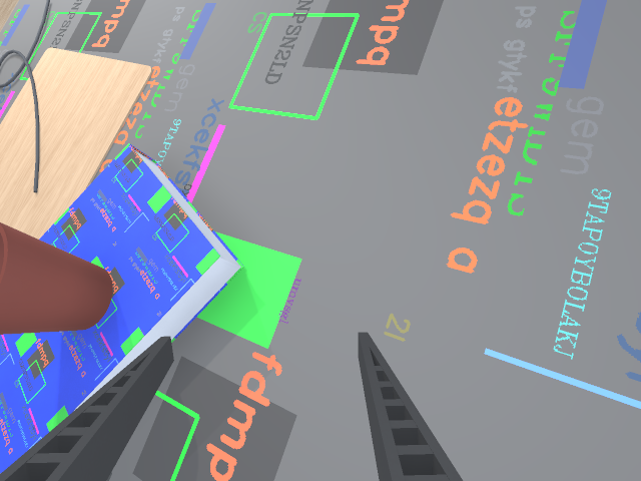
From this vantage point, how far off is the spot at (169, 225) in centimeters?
30.7cm
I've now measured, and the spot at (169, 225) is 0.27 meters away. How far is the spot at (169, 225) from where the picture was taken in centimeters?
27cm
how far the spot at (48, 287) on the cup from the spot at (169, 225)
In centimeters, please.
8cm
